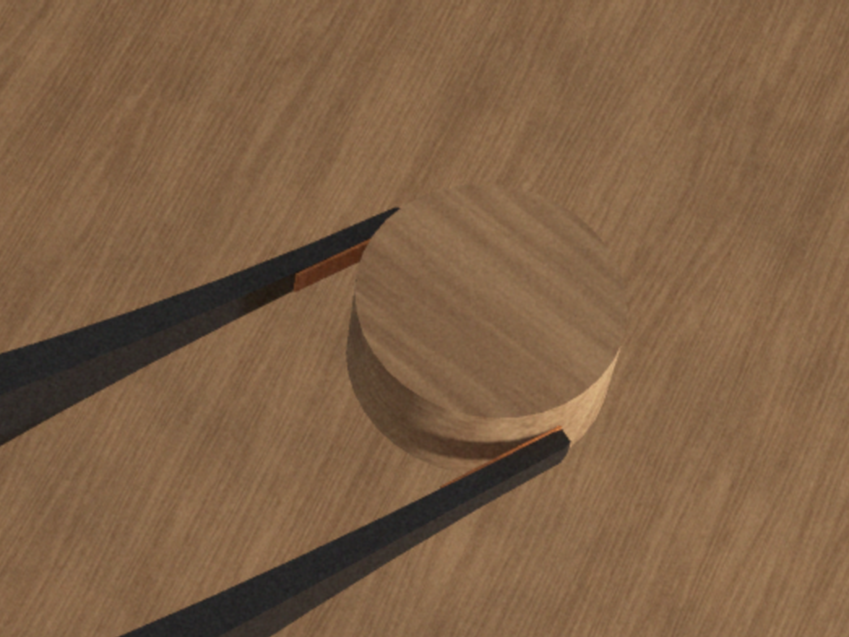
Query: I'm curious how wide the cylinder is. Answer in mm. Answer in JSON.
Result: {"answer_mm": 46}
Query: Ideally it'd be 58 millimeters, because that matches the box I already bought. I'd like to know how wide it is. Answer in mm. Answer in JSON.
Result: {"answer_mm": 46}
